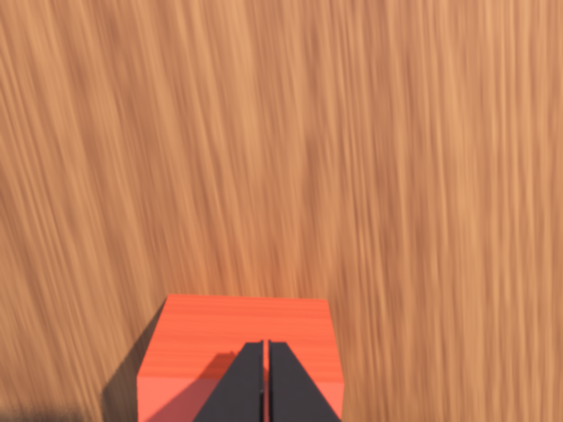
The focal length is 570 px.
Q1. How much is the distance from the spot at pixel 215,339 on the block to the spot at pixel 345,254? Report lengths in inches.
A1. ~2 inches.

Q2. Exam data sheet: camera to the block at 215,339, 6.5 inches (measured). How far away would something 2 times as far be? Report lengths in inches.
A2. 13 inches.

